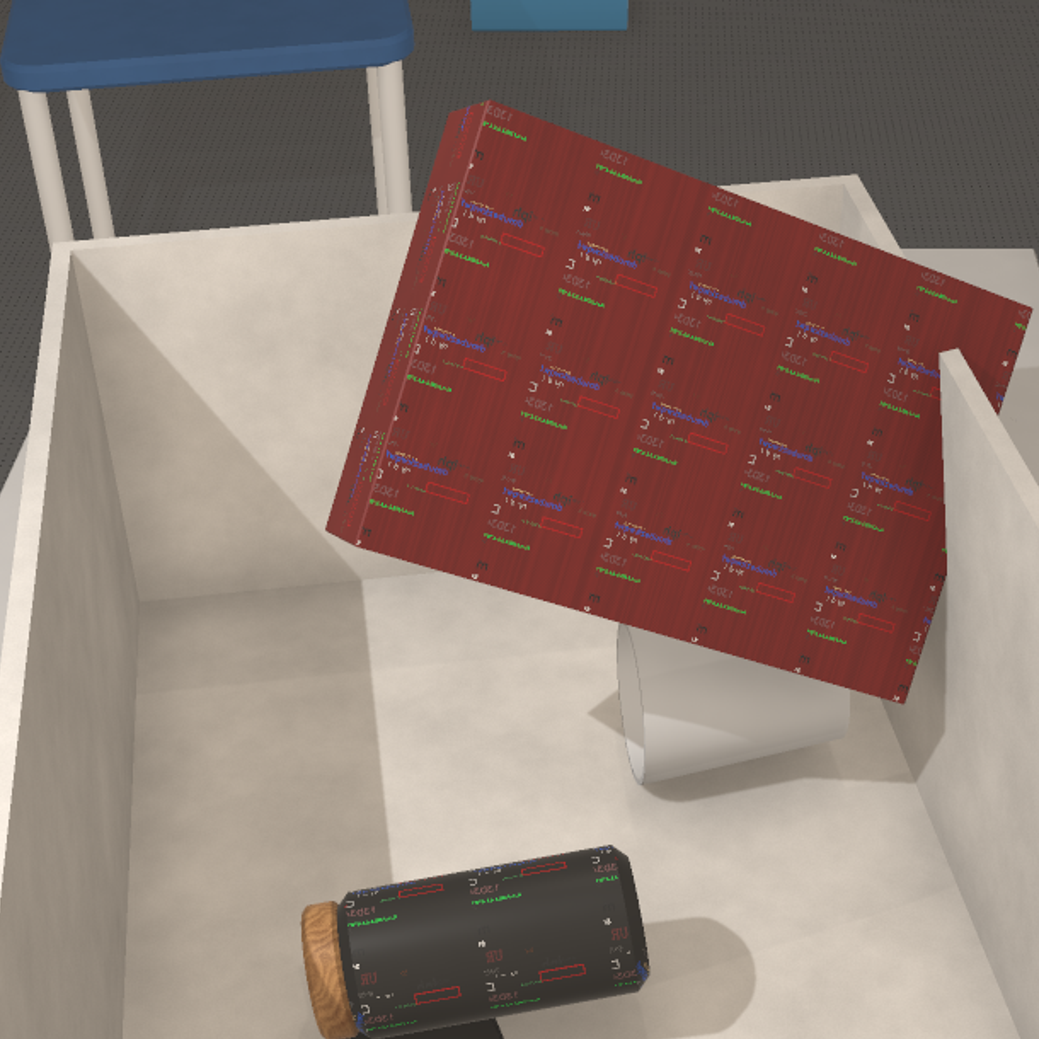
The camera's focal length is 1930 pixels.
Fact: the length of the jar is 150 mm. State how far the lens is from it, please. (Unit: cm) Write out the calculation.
Actual span ~ 15.0 cm (as stated)
Endpoints: (307, 975), (641, 915)
Apparent span = sqrt((641 - 307)**2 + (975 - 915)**2) = 339 px
Distance = focal length * actual span / apparent span = 1930 * 15.0 / 339 = 85.4 cm
